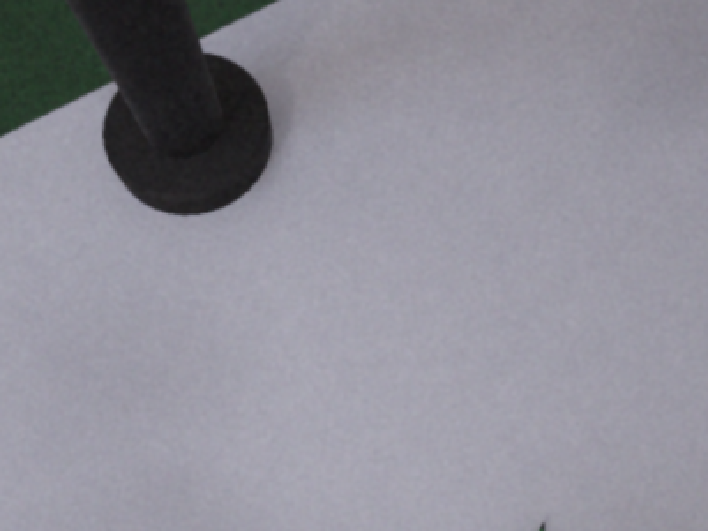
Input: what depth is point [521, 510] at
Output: 31cm.
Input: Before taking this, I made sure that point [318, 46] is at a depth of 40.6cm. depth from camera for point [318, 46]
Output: 40.6cm.
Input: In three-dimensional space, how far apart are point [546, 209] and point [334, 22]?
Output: 16.7cm.
